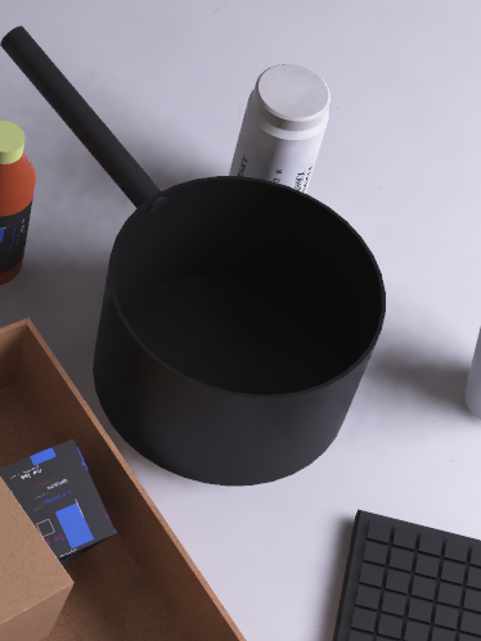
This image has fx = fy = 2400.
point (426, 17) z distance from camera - 2.07 metres
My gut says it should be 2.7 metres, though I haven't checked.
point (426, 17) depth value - 2.07 metres
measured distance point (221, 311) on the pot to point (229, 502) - 0.17 metres
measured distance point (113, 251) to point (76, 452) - 0.16 metres
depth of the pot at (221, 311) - 1.83 metres
